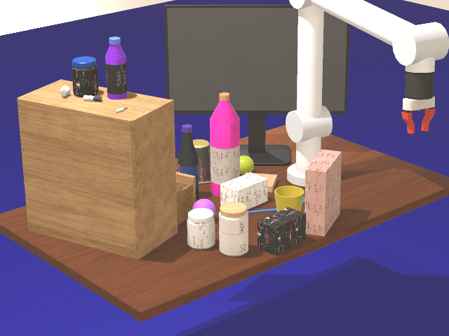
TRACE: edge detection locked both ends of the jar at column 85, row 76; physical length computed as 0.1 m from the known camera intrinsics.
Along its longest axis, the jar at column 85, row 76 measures 0.1 m.
